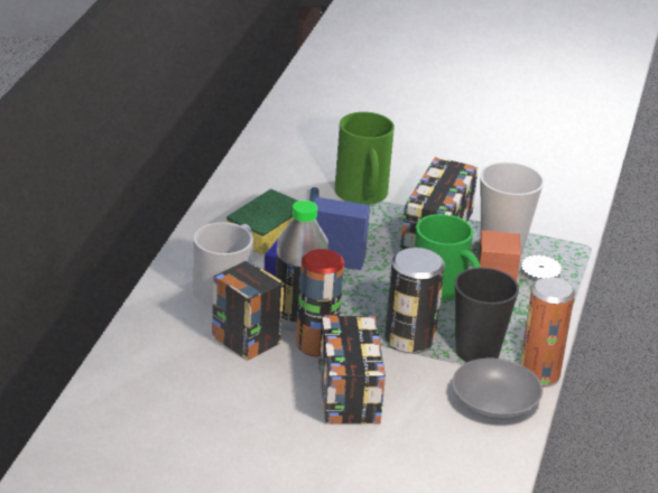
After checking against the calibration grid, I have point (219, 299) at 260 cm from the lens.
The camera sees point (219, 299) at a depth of 260 cm.
